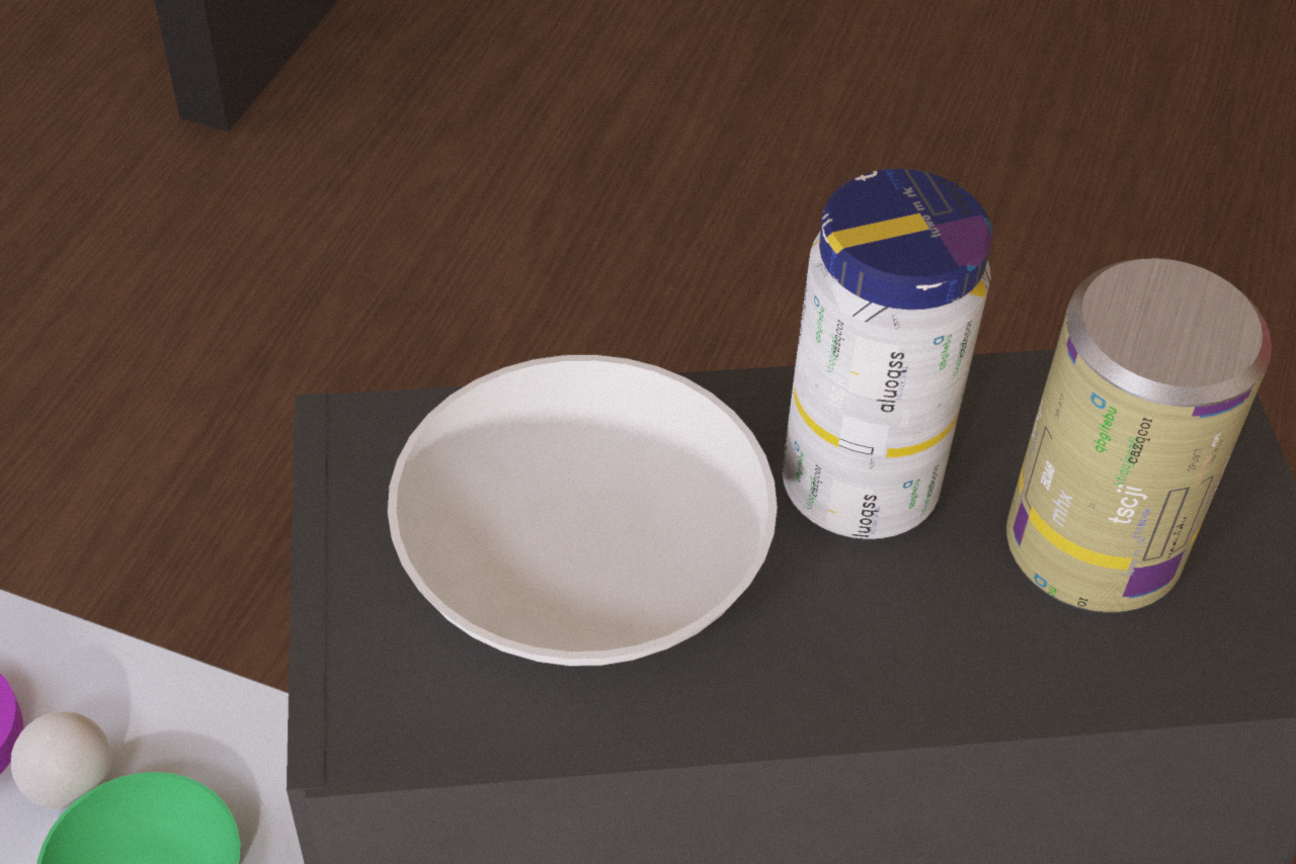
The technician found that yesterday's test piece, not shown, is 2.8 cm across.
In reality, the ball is 6.4 cm wide.
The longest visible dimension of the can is 13.1 cm.
